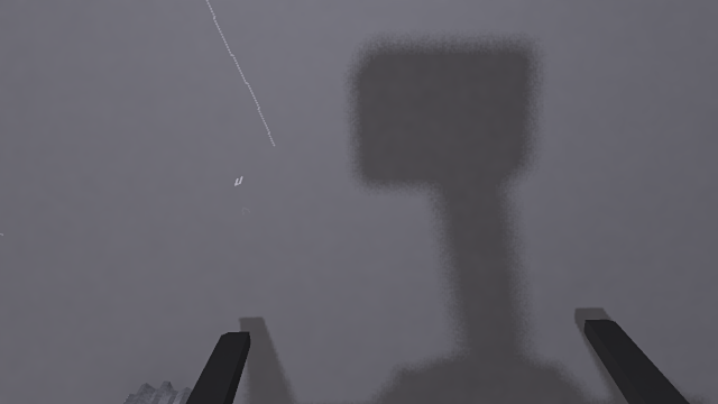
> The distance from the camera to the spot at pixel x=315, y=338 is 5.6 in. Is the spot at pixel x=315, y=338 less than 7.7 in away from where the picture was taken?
Yes.
